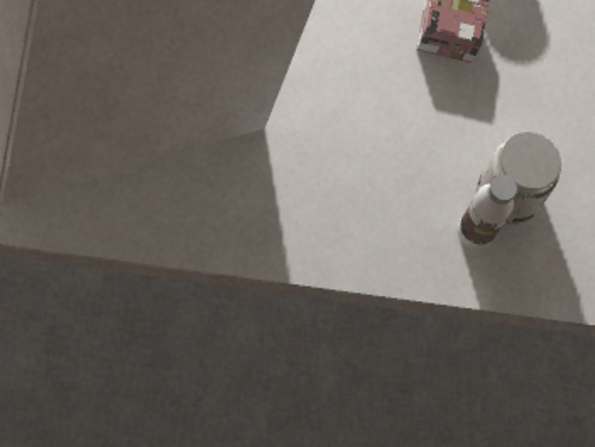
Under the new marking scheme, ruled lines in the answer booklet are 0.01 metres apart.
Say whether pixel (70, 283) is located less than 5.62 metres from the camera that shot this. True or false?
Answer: True
